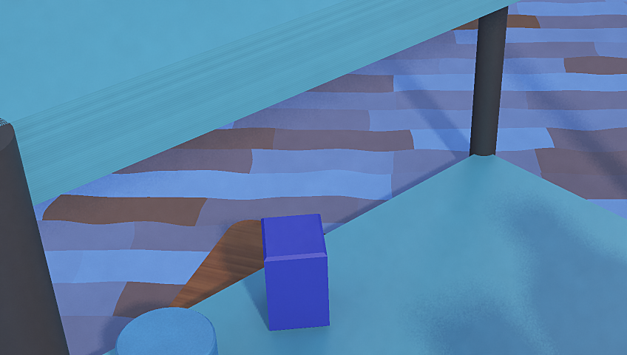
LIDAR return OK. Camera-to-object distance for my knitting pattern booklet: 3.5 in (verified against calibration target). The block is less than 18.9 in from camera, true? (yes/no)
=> yes
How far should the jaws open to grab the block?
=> 1.1 in
